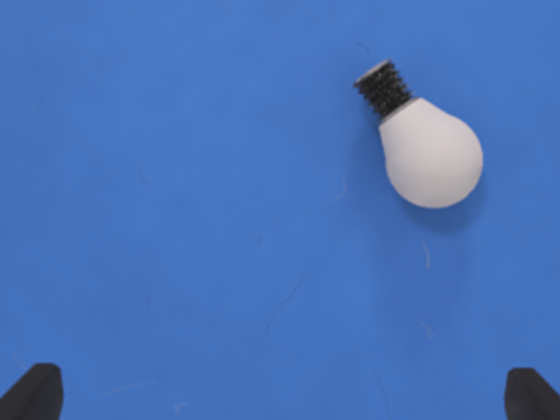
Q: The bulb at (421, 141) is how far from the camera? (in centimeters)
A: About 20.1 cm
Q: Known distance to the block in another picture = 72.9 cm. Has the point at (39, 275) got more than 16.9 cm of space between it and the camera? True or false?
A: True
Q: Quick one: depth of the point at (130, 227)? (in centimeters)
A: About 23.3 cm
